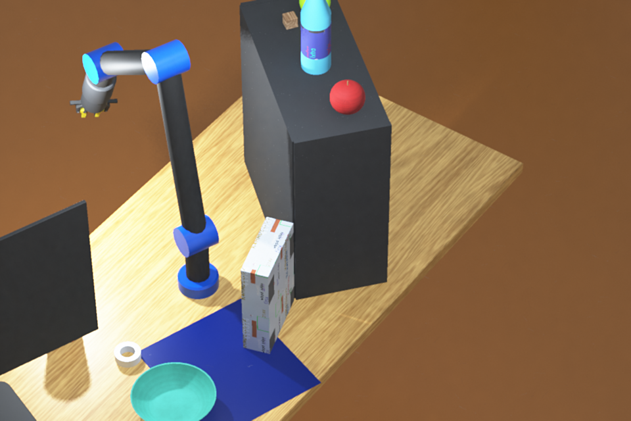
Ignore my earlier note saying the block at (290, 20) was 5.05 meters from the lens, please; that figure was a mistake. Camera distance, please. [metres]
4.88 meters
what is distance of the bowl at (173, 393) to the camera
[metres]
4.78 meters
